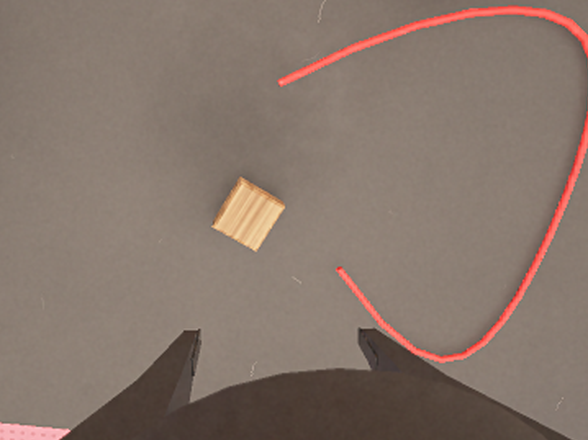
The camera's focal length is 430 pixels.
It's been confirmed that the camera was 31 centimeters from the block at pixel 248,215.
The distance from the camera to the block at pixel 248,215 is 31 centimeters.
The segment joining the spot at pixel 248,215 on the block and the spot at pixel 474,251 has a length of 18.7 centimeters.
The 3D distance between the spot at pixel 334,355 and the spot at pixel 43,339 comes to 24.5 centimeters.
